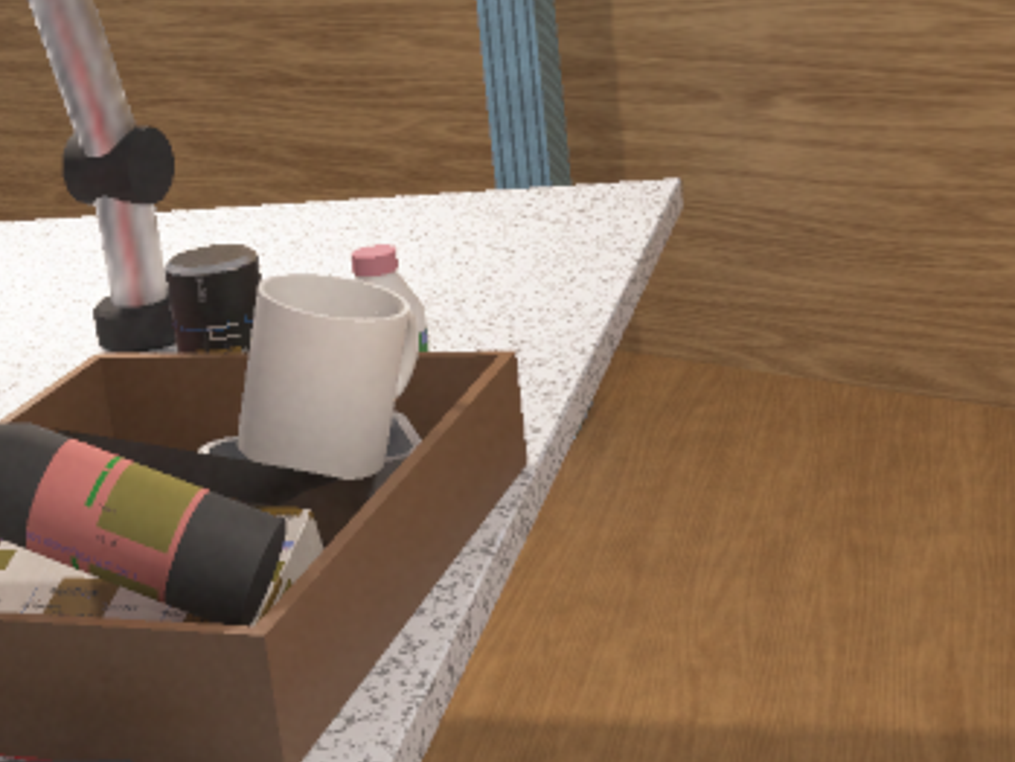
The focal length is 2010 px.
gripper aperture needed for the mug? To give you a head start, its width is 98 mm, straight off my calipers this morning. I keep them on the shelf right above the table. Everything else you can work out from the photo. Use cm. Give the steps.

Physical span ≈ 9.8 cm (your figure)
So the width is 9.8 cm.
